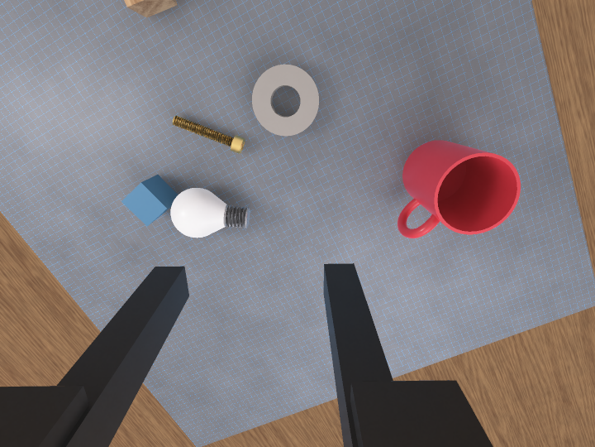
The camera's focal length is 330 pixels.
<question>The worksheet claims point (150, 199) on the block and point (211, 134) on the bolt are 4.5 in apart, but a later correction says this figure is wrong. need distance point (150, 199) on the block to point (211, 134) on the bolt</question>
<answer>around 3.9 in</answer>
